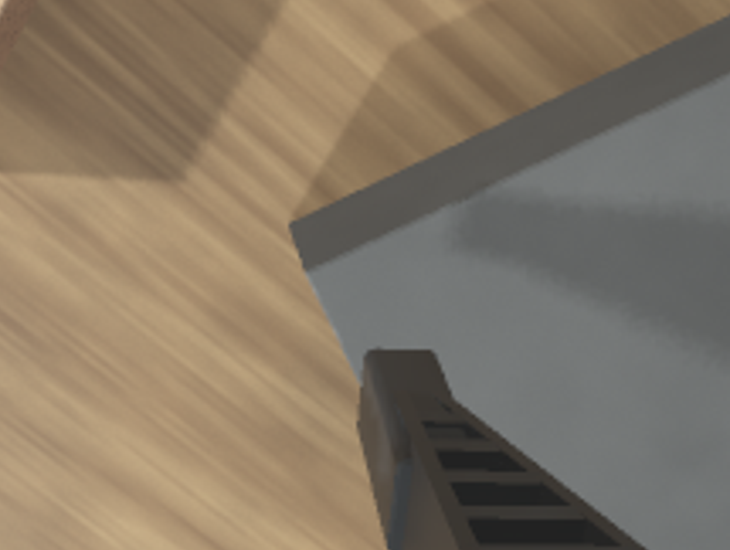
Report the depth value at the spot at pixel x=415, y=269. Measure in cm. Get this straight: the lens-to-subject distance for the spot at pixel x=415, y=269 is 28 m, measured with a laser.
About 28 centimeters, going by the photo. Is 28 m a typo?

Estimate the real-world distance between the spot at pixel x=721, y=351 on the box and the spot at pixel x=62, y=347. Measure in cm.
18 centimeters

